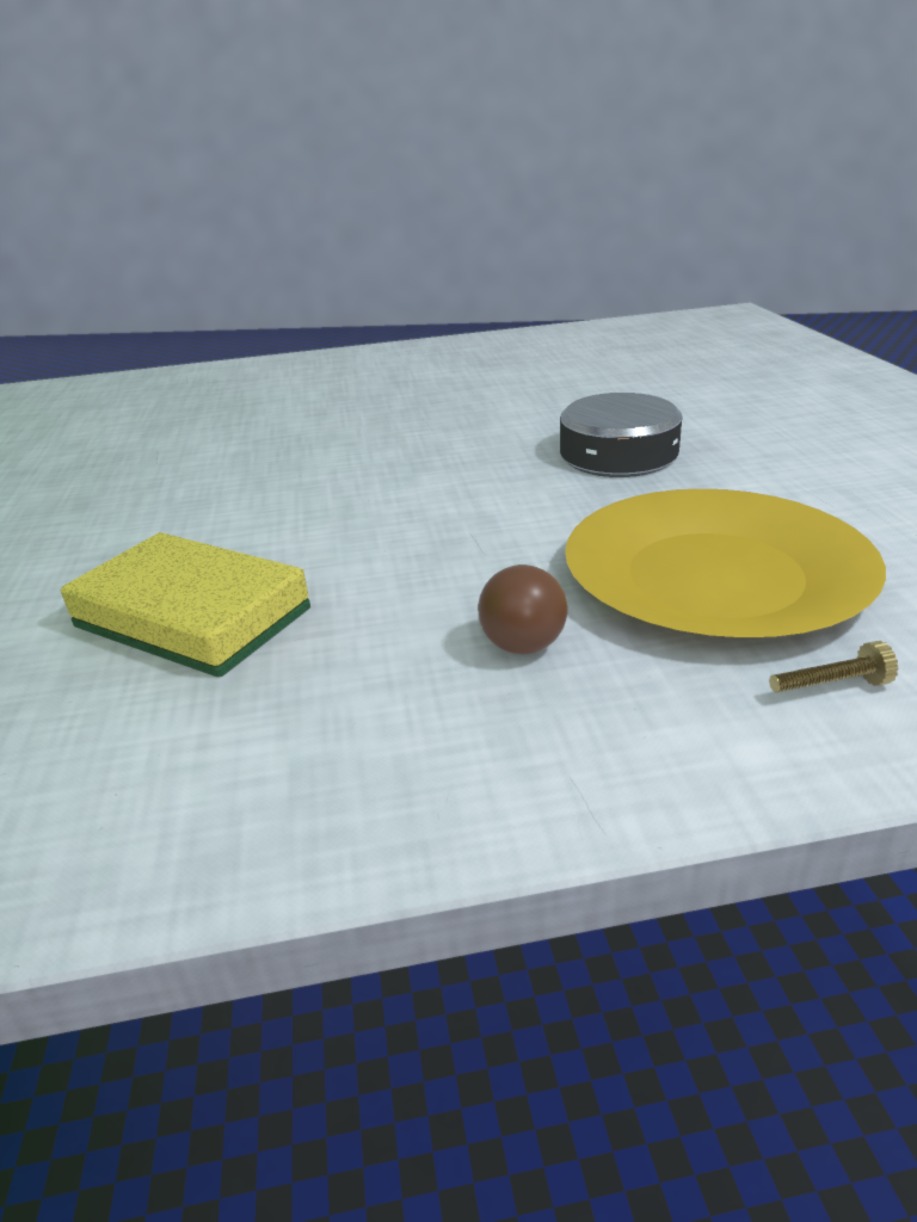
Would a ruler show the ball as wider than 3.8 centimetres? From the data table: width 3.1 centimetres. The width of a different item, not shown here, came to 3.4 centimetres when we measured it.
no
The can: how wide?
about 6.2 centimetres
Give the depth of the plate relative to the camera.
about 34.1 centimetres
